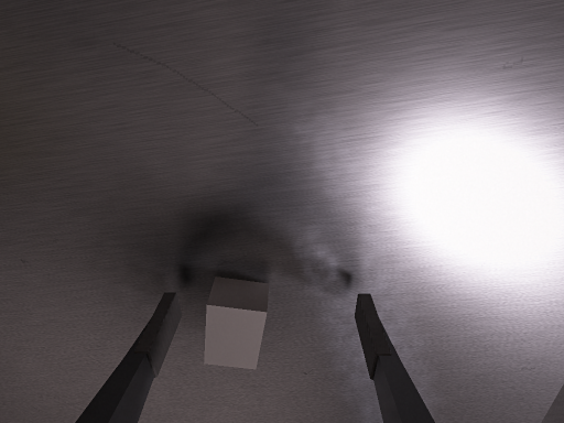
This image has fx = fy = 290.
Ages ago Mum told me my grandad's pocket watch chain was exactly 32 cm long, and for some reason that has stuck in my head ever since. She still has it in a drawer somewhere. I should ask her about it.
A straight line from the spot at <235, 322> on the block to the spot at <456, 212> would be 11 cm long.
